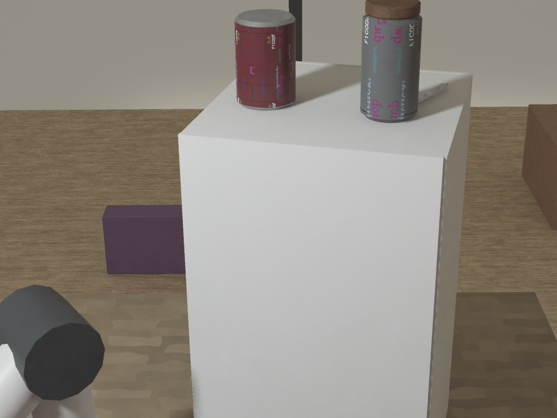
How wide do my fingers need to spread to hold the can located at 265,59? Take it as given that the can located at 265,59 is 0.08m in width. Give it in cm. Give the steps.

True span = 8.0 cm, as given
So the width is 8.0 cm.
